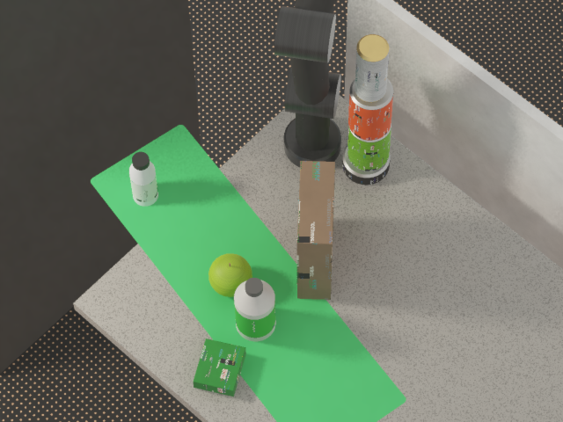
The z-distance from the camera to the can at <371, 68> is 3.28m.
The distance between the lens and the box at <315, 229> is 3.31m.
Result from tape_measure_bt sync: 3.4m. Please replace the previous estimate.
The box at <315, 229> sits 3.4m from the camera.
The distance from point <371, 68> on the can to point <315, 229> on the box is 0.29m.
